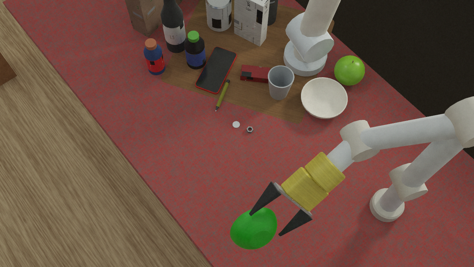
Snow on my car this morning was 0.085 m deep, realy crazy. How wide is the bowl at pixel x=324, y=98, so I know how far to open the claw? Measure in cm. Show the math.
Distance from the camera ≈ 134.5 cm
Edge pixels: (301, 98), (347, 98)
Apparent span = 347 - 301 = 46 px
Focal length ≈ 490 px
Real span = distance from the camera × apparent span / focal length = 134.5 × 46 / 490 = 12.6 cm
